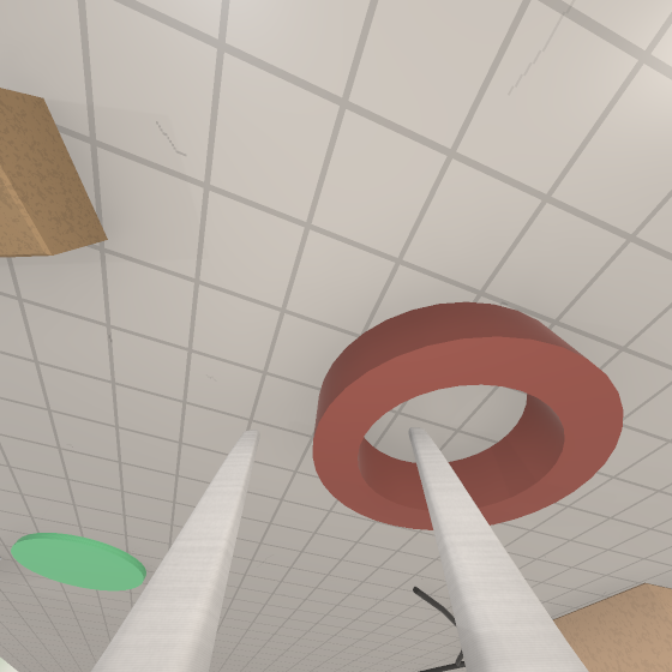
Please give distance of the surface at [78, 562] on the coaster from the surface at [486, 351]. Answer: 13.5 inches
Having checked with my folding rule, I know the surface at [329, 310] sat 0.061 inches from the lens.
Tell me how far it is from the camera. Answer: It looks closer to 4 inches, so I'd double-check that 0.061 inches.
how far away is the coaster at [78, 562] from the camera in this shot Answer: 8.8 inches
